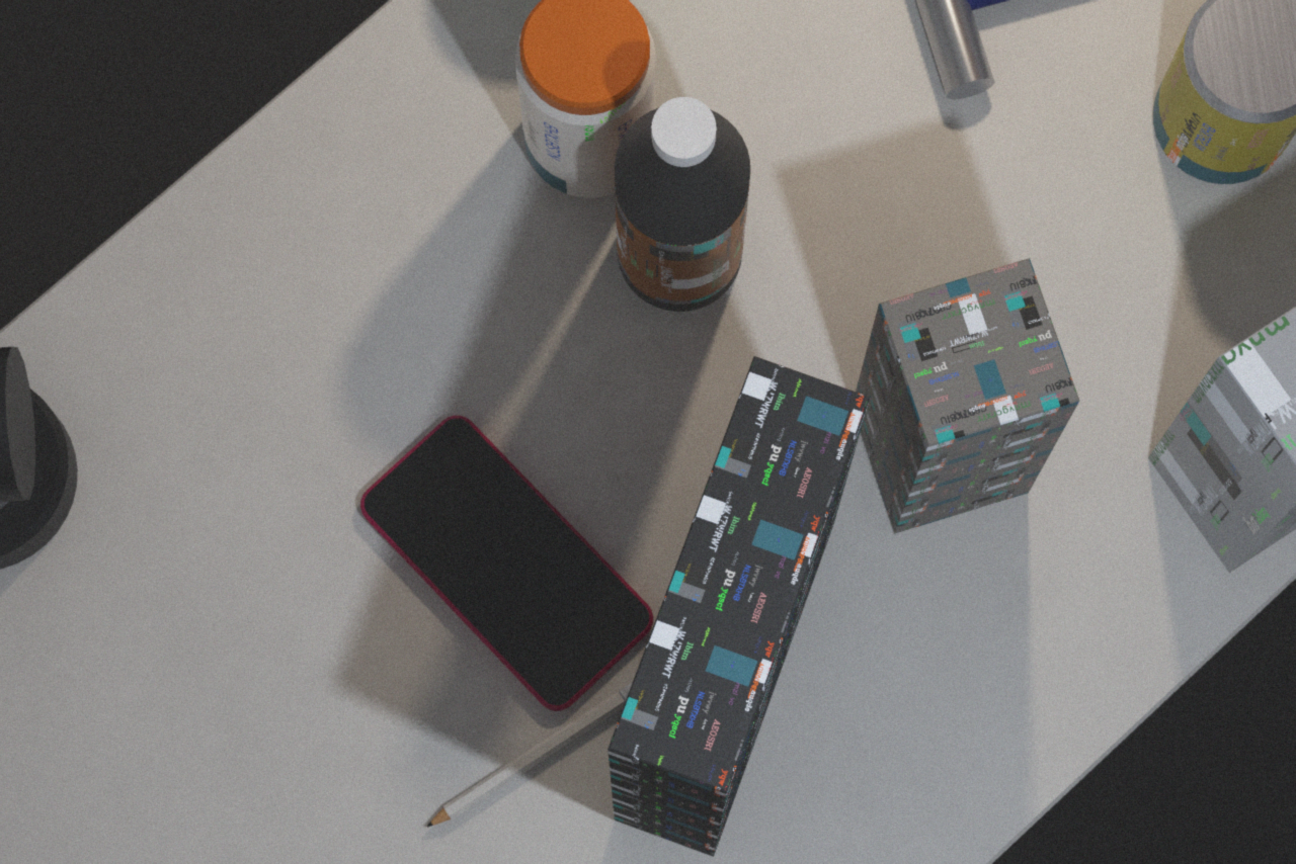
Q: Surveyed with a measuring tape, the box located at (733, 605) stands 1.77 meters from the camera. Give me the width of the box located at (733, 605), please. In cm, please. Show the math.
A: Distance ~ 177.0 cm (your figure)
Edges: (669, 582), (795, 628)
Apparent size = sqrt((795 - 669)**2 + (628 - 582)**2) = 134 px
Focal length ~ 3210 px
Actual size = distance * apparent size / focal length = 177.0 * 134 / 3210 = 7.4 cm
